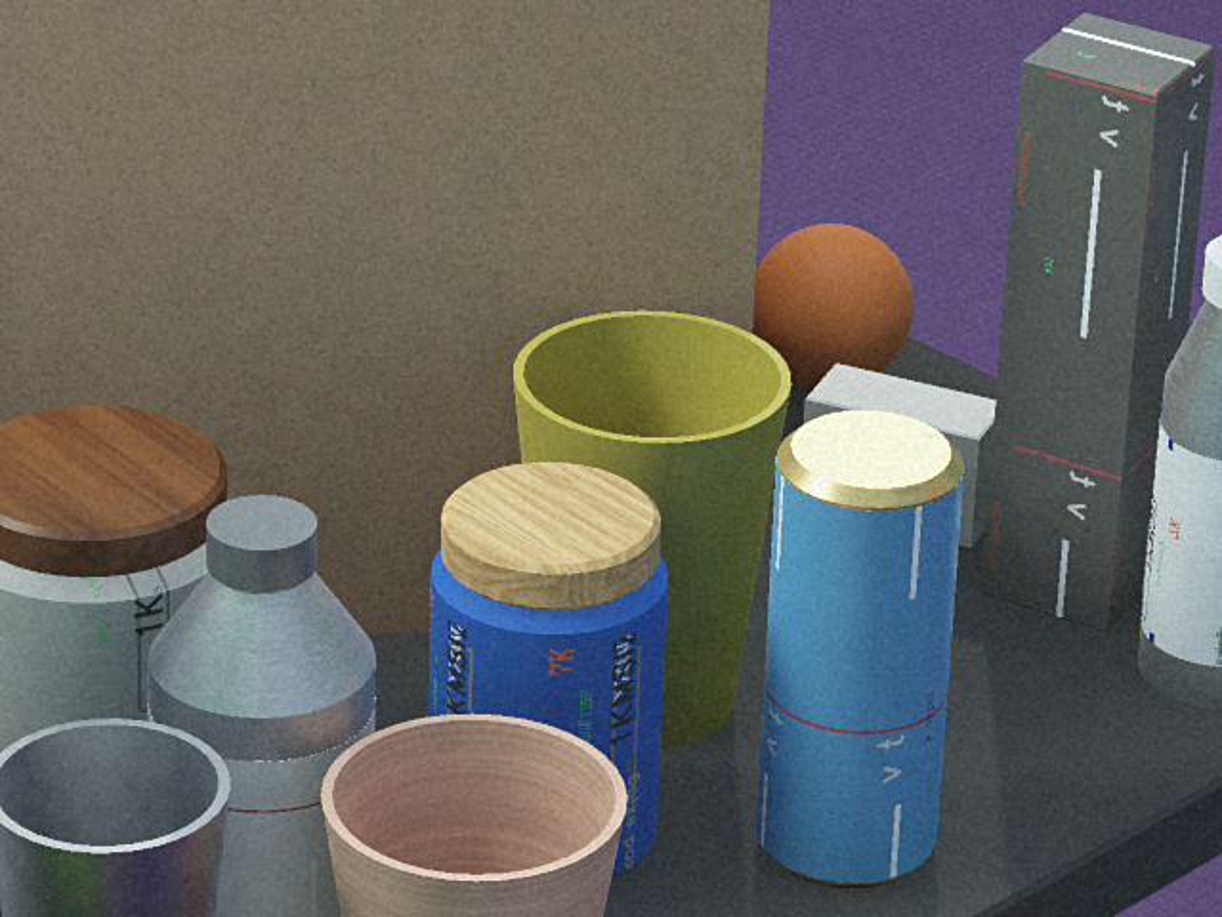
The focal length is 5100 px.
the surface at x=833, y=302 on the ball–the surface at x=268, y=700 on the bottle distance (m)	0.4
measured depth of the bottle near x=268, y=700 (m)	1.4
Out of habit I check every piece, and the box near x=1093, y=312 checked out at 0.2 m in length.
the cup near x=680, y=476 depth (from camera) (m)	1.5
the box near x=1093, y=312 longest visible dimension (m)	0.2
